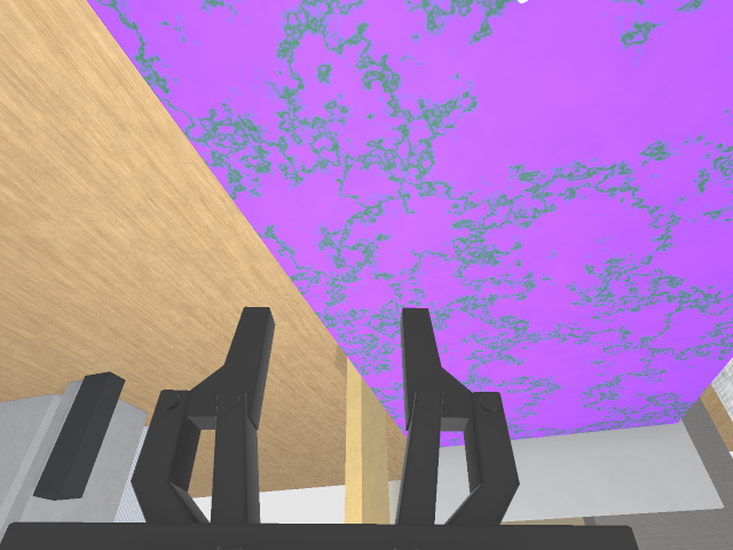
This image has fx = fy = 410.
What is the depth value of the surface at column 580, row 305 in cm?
59.1
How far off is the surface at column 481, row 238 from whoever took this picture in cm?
48
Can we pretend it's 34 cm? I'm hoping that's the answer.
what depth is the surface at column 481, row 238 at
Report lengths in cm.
48
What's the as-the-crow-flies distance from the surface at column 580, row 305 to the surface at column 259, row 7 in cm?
53.7
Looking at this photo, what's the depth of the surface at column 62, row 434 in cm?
206.6
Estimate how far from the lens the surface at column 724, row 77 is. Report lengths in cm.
33.6
